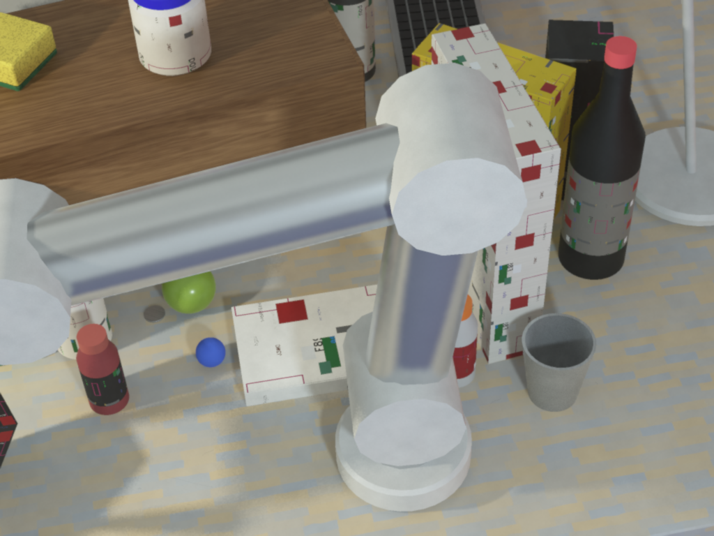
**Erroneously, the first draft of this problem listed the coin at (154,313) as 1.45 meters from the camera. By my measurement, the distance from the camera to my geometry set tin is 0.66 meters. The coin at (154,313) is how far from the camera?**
1.48 meters

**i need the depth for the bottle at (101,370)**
1.33 meters

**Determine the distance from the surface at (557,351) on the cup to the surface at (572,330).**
0.04 meters

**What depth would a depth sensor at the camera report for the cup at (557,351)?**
1.38 meters

